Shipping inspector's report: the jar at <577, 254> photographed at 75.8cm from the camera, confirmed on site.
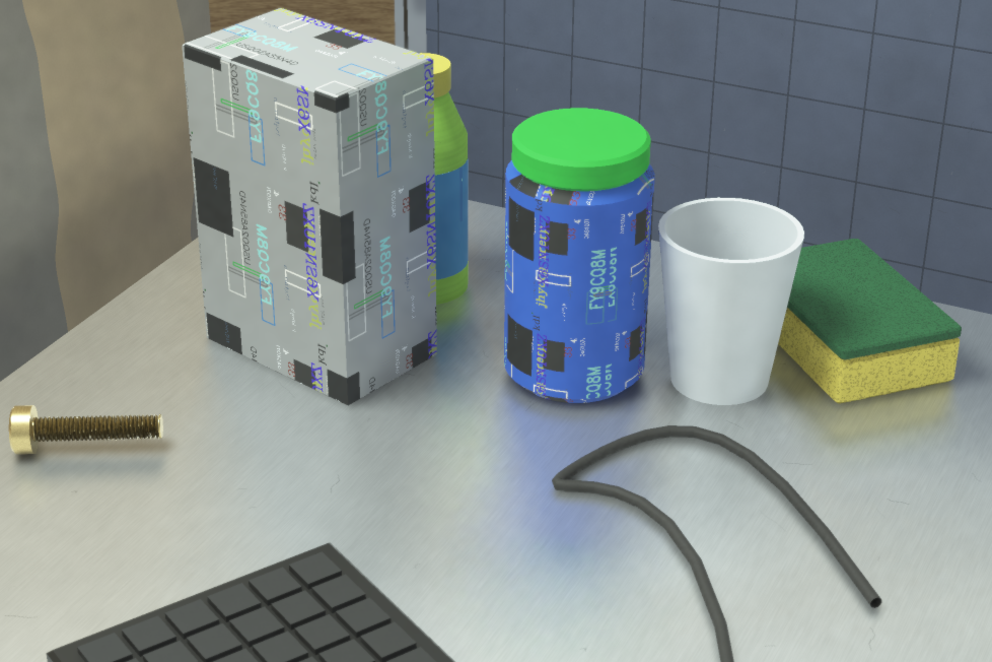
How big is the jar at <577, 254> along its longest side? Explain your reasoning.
Depth = 75.8 cm (given)
Edges: (569, 402), (583, 109)
Span in the image = sqrt((583 - 569)**2 + (402 - 109)**2) = 293 px
Focal length ~ 1900 px
Actual span = depth * span in the image / focal length = 75.8 * 293 / 1900 = 11.7 cm
